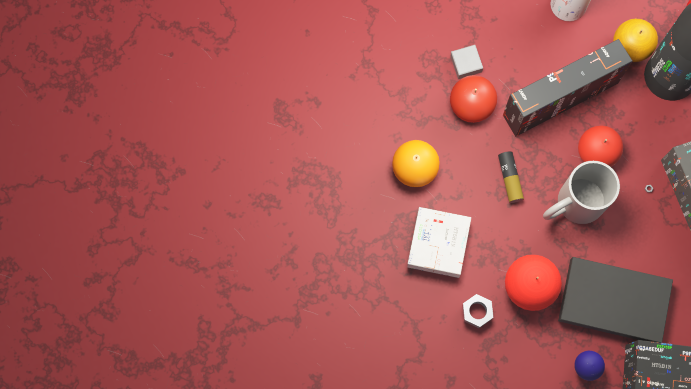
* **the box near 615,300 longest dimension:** 0.14 meters
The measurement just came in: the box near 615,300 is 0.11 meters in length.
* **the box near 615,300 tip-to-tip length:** 0.11 meters
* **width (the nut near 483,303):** 0.04 meters
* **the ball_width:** 0.03 meters
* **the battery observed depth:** 1.16 meters
